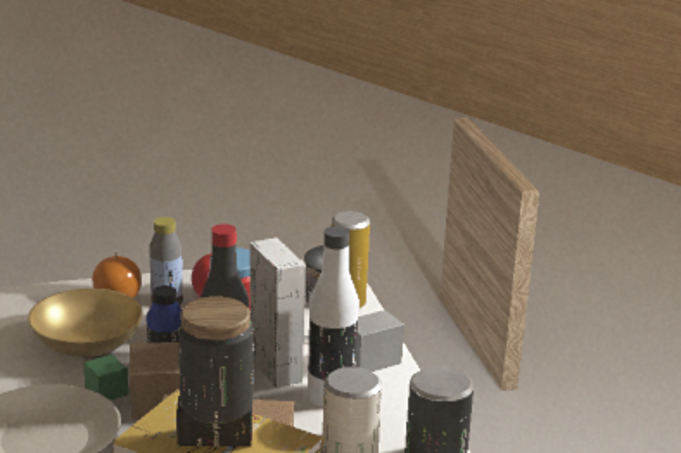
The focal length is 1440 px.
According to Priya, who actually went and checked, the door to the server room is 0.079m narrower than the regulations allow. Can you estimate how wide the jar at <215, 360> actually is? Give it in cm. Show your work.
Depth: about 154.0 cm
Endpoints: (180, 360), (251, 360)
Span in pixels = 251 - 180 = 71 px
Real span = depth * span in pixels / focal length = 154.0 * 71 / 1440 = 7.6 cm
